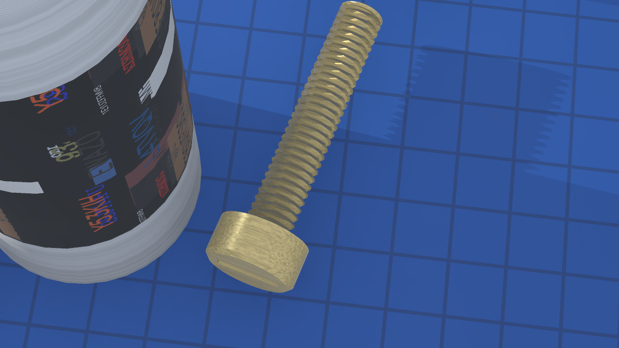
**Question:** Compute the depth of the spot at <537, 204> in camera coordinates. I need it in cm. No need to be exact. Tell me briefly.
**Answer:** Approximately 44 centimetres.

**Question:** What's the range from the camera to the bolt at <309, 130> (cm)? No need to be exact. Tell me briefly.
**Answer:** Roughly 43 centimetres.

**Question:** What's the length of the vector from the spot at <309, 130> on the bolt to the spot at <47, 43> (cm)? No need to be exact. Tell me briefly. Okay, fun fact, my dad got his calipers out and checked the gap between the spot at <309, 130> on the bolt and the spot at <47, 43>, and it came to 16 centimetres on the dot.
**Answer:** 16 centimetres, as you mentioned.

